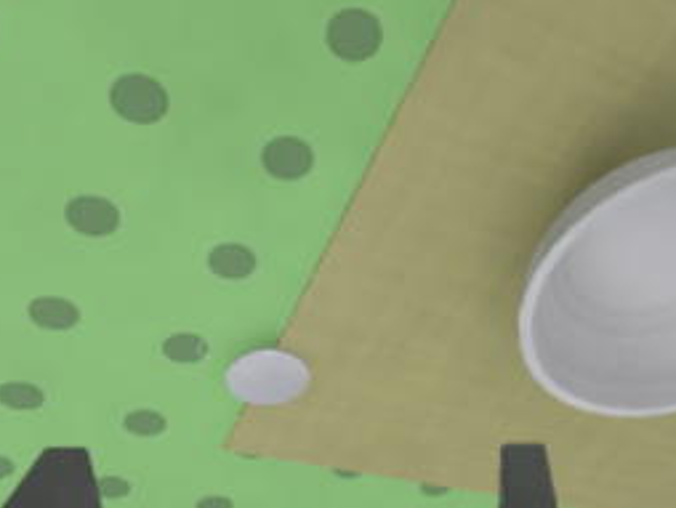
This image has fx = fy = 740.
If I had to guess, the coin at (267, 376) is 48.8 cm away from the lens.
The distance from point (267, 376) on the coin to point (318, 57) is 9.9 cm.
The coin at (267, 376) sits 22.2 cm from the camera.
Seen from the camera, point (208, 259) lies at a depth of 19.9 cm.
